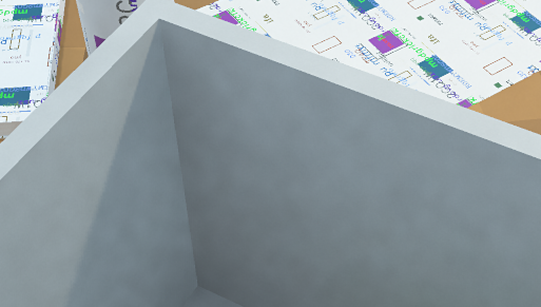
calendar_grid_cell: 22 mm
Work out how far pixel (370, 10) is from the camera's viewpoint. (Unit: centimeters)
The range from the camera to pixel (370, 10) is 82.3 cm.
